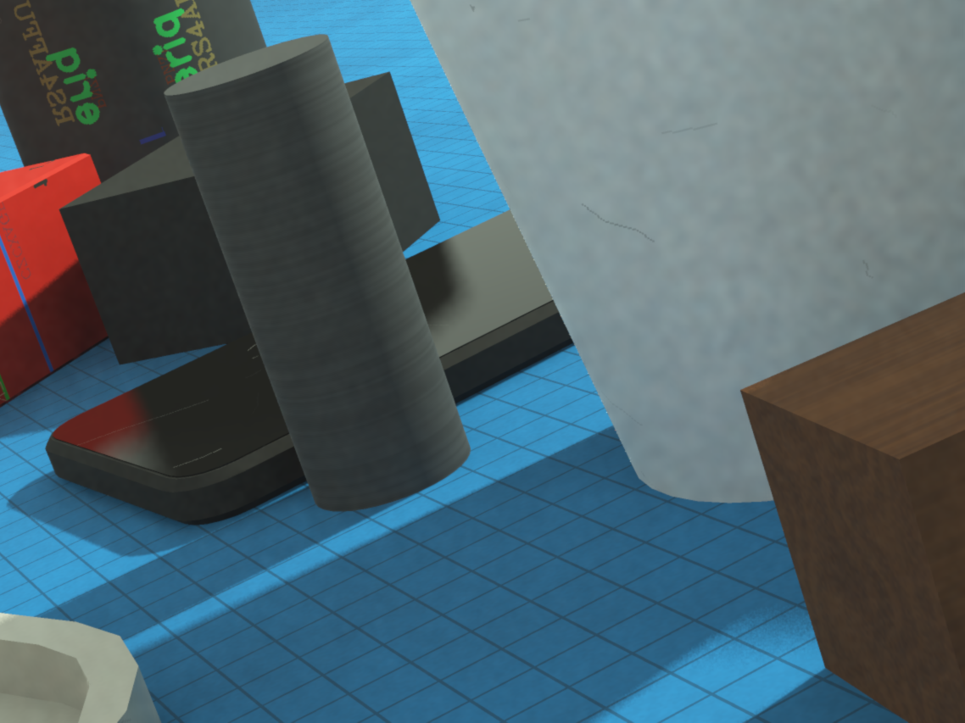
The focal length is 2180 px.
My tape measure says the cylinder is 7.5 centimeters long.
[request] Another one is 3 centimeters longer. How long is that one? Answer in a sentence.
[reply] That would be 10.5 centimeters.
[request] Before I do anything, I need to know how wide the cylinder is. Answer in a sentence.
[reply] The cylinder measures 2.7 centimeters across.
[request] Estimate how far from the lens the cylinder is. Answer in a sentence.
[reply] In camera coordinates, the cylinder has a depth of 33.9 centimeters.
